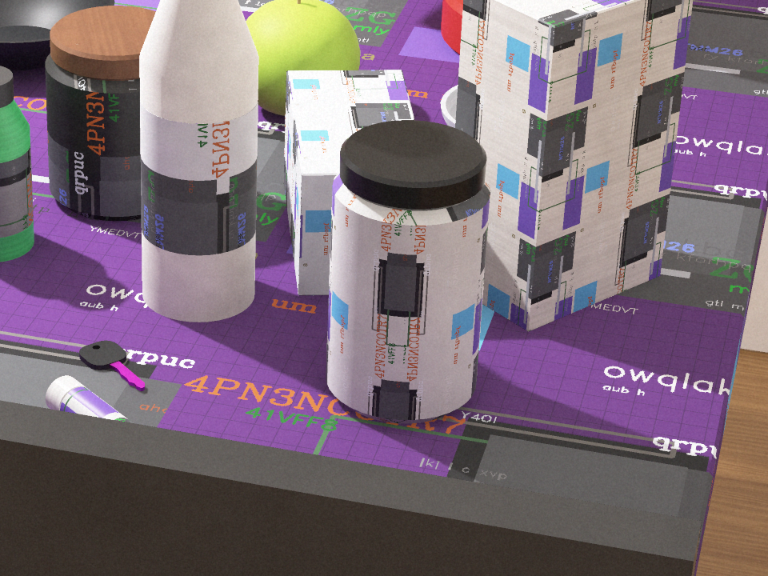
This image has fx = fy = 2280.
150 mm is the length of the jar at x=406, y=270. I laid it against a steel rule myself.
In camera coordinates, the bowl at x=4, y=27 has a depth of 1547 mm.
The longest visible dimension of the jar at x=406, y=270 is 150 mm.
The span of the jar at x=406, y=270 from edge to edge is 76 mm.
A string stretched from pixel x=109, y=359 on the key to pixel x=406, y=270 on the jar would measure 181 mm.
